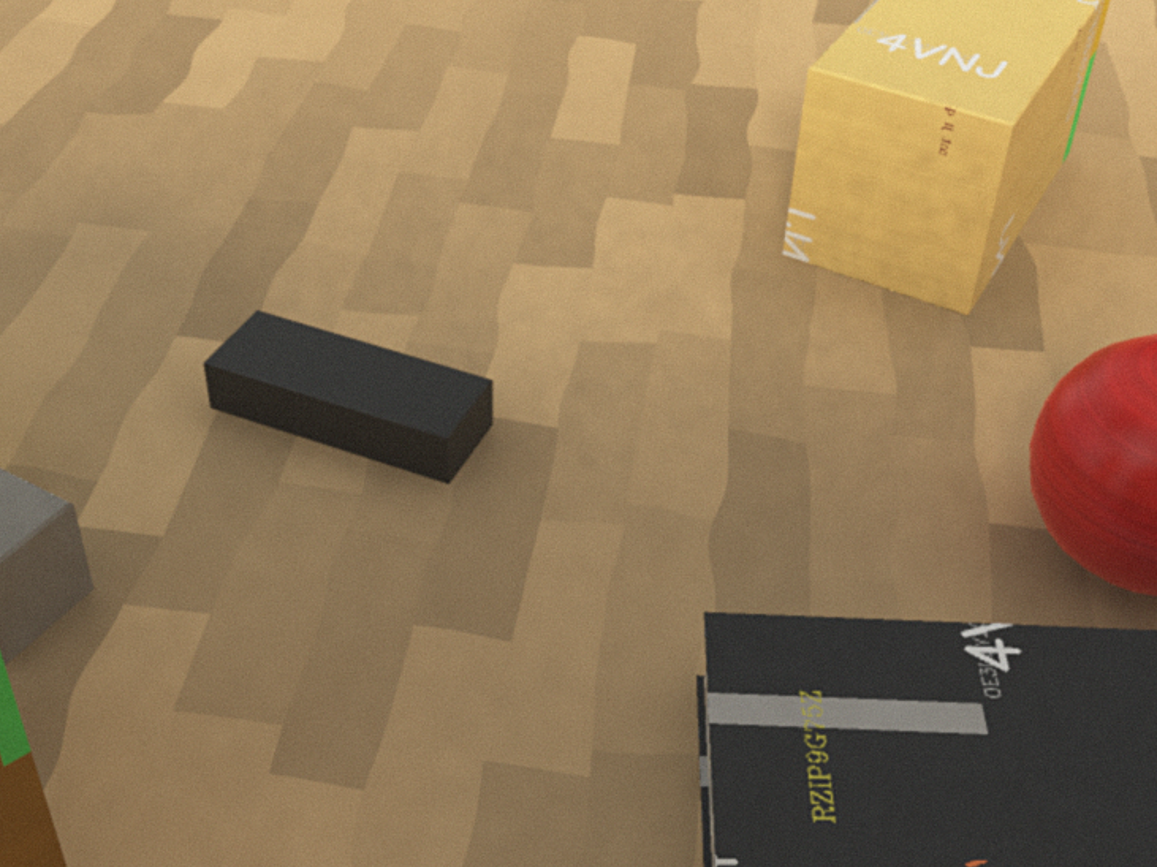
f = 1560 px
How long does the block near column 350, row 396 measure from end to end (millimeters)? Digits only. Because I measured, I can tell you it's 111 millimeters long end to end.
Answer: 111
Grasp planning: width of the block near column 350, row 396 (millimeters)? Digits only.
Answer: 44
